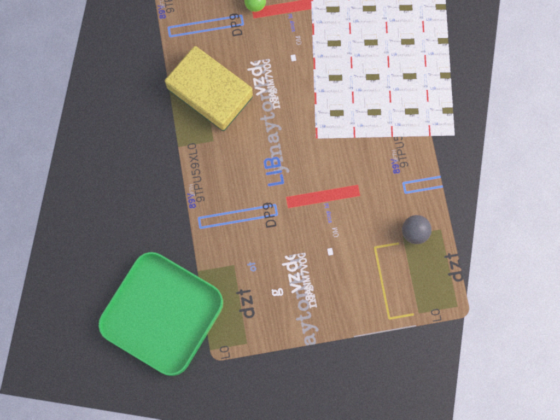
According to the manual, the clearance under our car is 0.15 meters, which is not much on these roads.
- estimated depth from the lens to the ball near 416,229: 1.39 meters.
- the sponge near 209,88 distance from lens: 1.45 meters.
